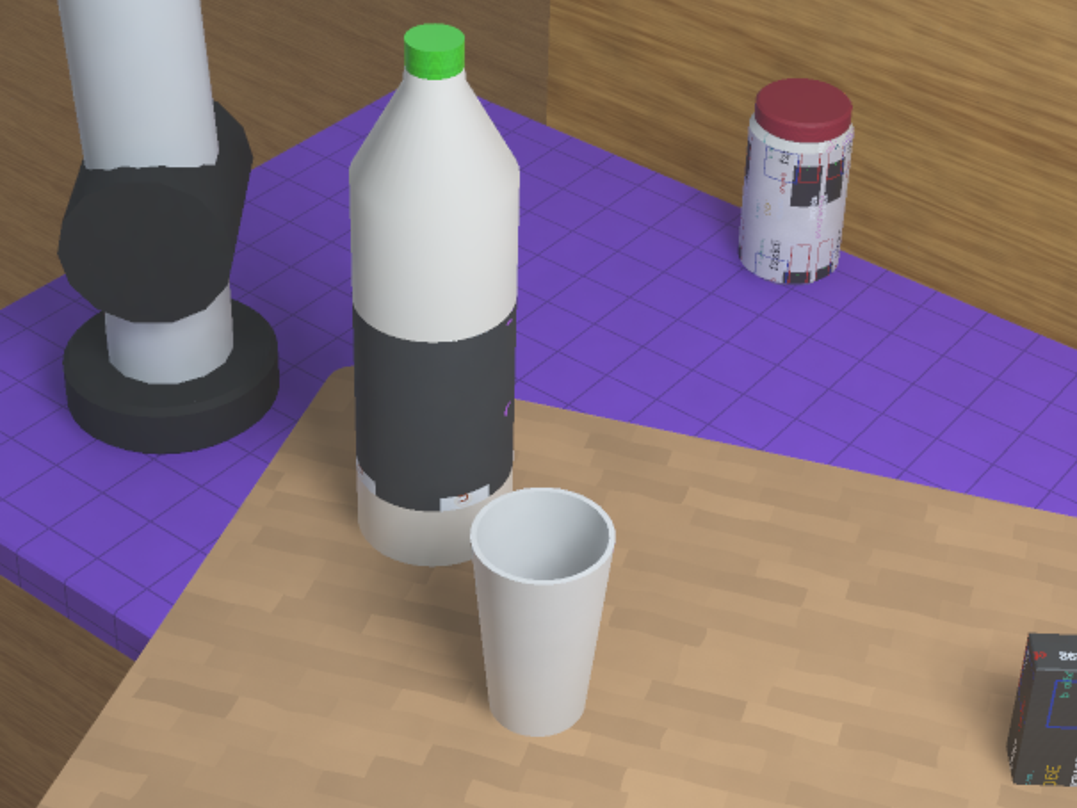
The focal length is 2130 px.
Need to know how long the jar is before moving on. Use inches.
About 5.4 inches

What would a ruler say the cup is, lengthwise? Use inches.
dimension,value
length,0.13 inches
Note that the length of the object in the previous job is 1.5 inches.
I think there's been a mix-up: it looks like 5 inches, not 0.13 inches.

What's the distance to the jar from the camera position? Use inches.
About 54.9 inches

